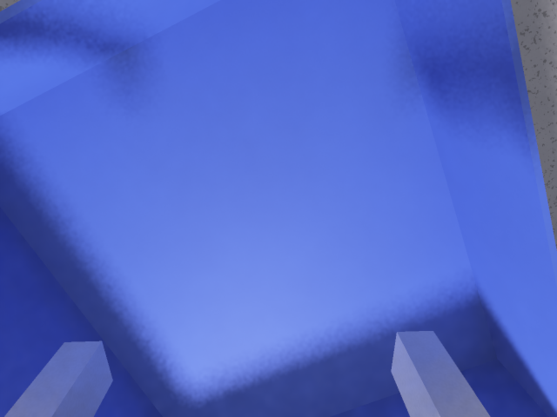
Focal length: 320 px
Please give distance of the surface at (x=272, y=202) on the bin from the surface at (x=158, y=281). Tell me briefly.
Close to 86 mm.
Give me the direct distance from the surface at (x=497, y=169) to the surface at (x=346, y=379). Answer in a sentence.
My estimate is 170 mm.
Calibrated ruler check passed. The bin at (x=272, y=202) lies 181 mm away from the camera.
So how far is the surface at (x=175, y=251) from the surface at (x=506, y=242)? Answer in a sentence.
I get 172 mm.
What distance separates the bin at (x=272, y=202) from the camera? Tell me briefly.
181 mm.
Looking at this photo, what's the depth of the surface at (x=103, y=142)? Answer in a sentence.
The camera is 168 mm from the surface at (x=103, y=142).
